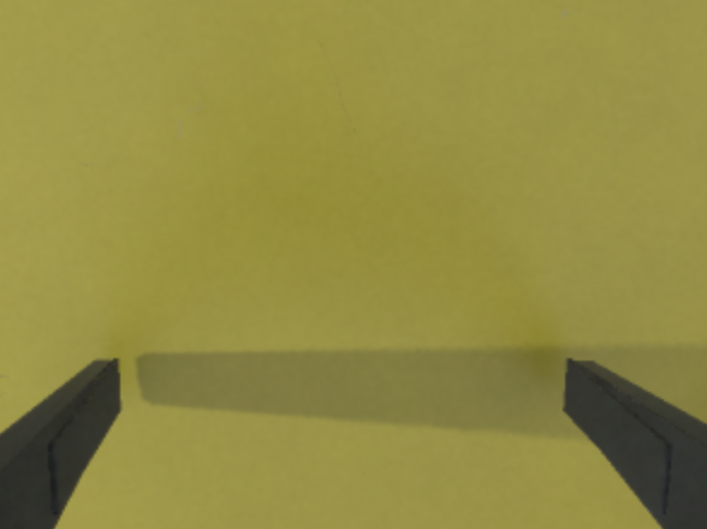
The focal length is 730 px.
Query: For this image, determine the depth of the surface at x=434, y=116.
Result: Approximately 0.148 metres.
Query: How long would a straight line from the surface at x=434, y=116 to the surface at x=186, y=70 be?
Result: Approximately 0.05 metres.
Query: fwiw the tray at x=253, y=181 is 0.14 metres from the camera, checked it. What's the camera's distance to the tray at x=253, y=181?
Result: 0.14 metres.
